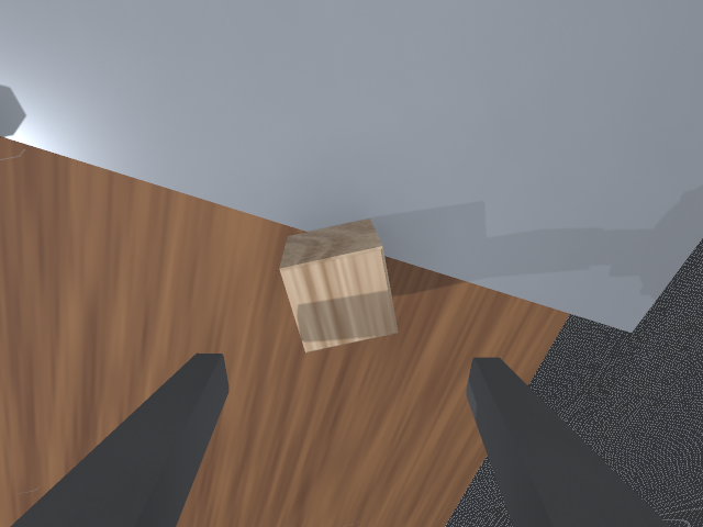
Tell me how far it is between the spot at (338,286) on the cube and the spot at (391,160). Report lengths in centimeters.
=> 5.7
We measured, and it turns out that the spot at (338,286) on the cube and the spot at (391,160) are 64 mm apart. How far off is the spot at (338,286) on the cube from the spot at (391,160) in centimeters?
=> 6.4
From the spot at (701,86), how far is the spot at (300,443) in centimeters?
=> 27.8
